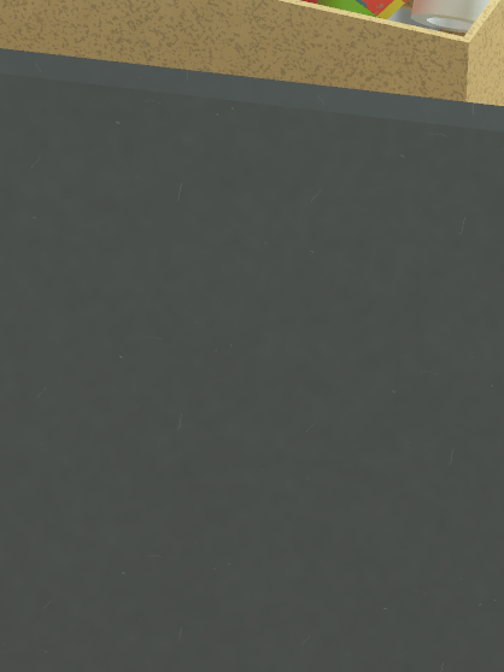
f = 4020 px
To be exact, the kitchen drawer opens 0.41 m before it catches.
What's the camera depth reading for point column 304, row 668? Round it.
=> ~1.9 m
